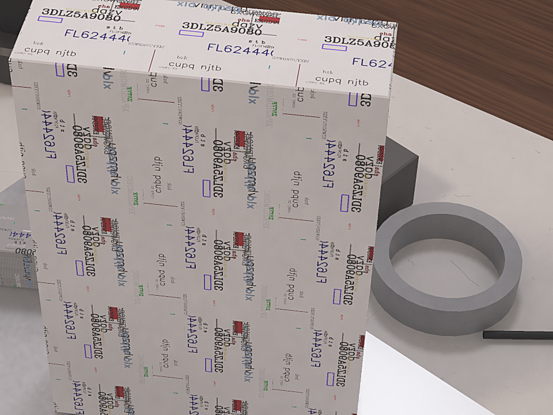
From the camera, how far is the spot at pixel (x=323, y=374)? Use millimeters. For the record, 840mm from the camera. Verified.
840mm.

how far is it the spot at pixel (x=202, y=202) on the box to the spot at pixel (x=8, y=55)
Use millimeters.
388mm.

